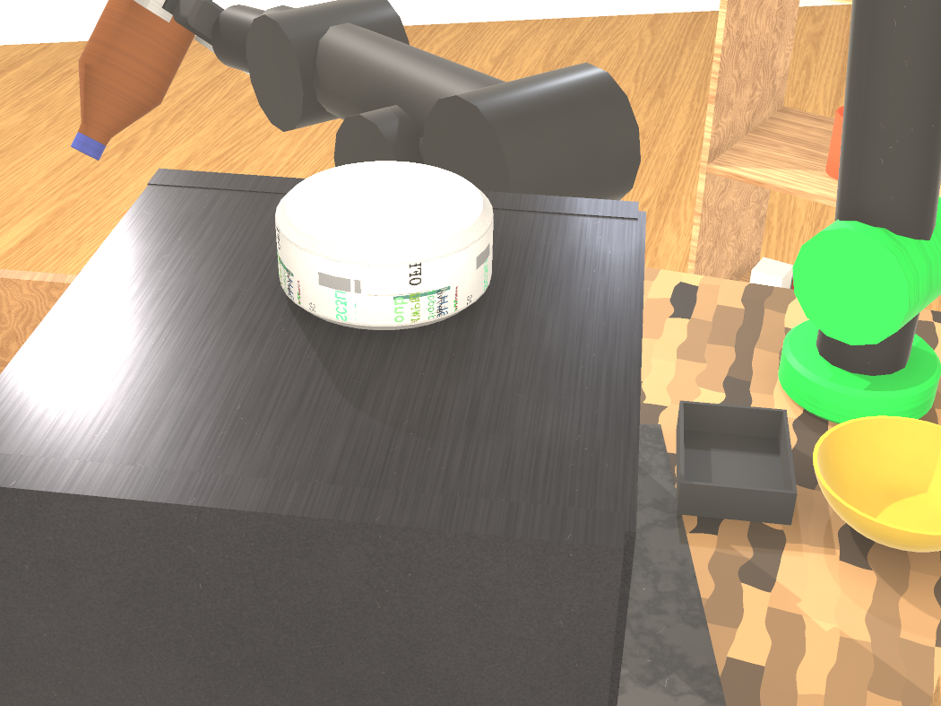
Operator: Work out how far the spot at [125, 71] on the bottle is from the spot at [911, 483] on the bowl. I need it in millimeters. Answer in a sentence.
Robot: A string stretched from the spot at [125, 71] on the bottle to the spot at [911, 483] on the bowl would measure 803mm.
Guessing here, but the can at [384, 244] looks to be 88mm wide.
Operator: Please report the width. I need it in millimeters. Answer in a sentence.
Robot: The span of the can at [384, 244] from edge to edge is 82mm.
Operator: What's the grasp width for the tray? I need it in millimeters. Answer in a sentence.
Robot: The width across the tray works out to 84mm.
